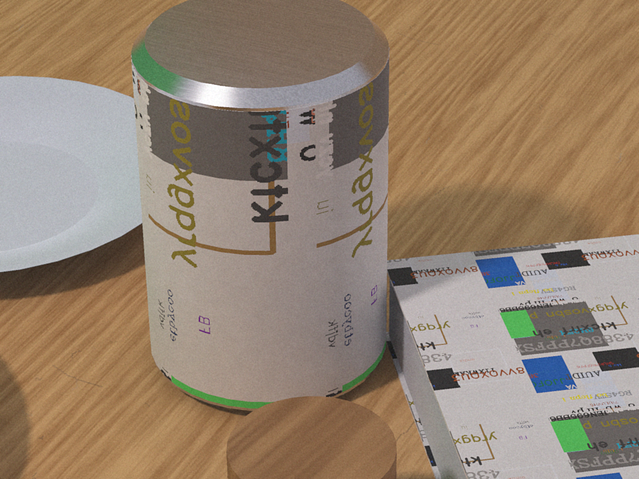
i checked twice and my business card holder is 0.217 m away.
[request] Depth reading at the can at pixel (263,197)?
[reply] 0.531 m.
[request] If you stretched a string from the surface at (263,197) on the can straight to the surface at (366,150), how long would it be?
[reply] 0.033 m.
